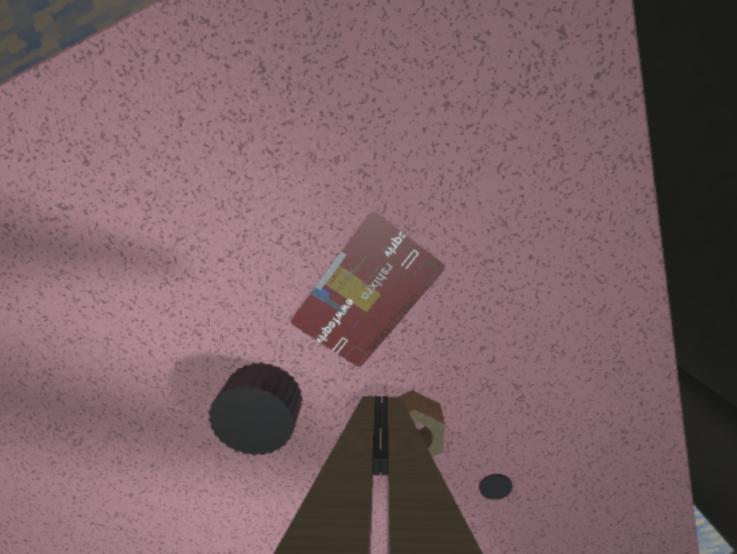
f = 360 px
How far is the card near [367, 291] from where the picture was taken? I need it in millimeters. 217
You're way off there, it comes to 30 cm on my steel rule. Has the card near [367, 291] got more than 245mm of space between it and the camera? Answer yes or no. yes
